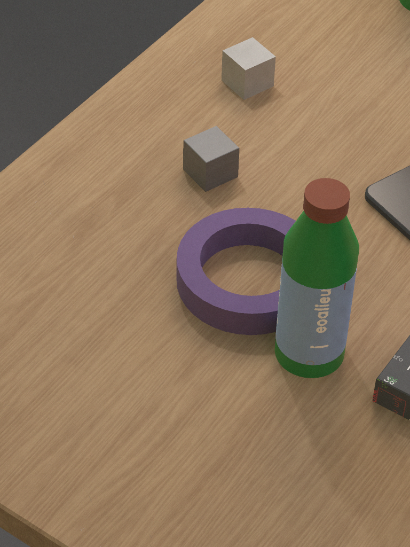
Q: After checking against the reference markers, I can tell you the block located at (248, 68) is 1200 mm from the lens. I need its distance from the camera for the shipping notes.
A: The camera is 1200 mm from the block located at (248, 68).
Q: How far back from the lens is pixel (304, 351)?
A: 995 mm.
